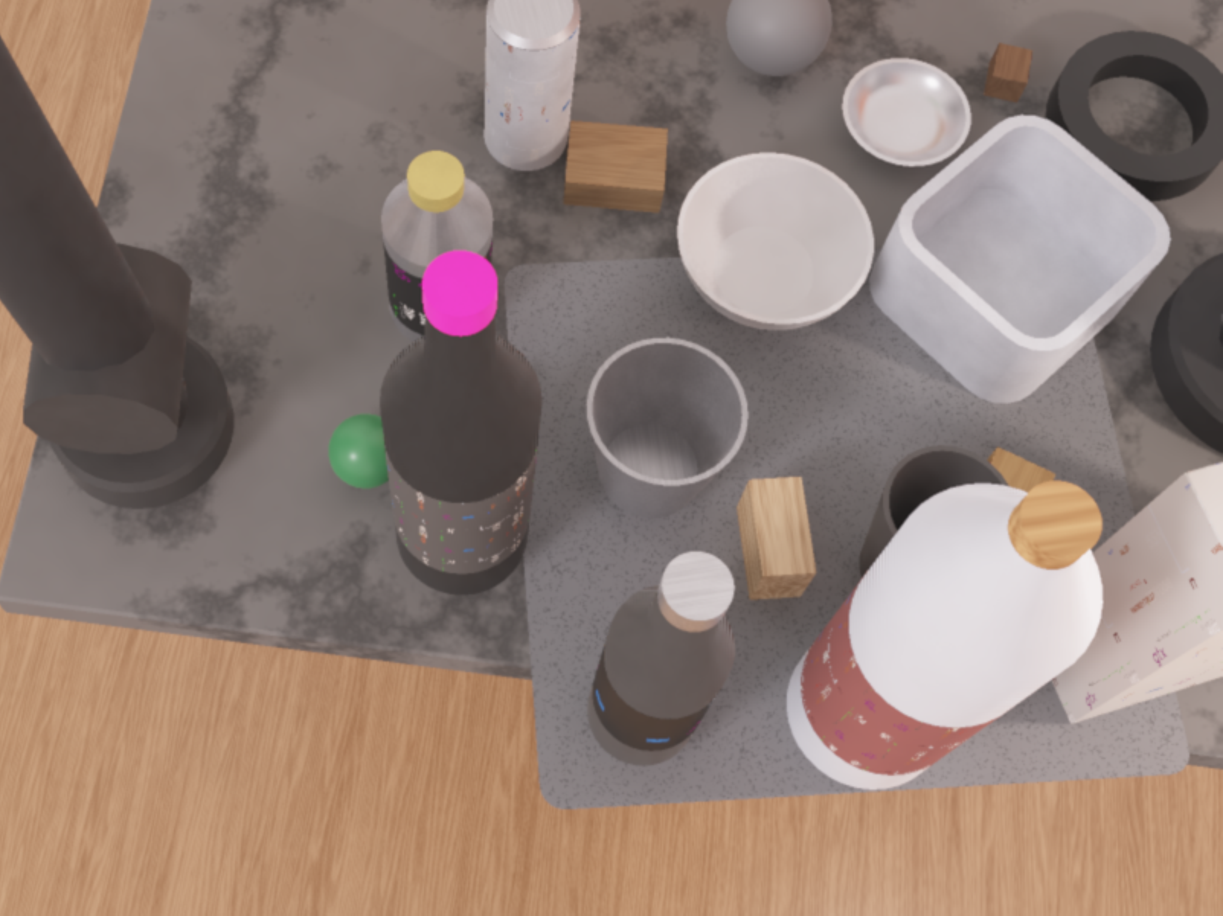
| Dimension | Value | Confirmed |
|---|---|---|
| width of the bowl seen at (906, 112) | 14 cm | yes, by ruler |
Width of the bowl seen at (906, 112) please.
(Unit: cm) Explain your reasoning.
Actual span ≈ 14.0 cm, as given
There's nothing to calculate: the width is 14.0 cm.
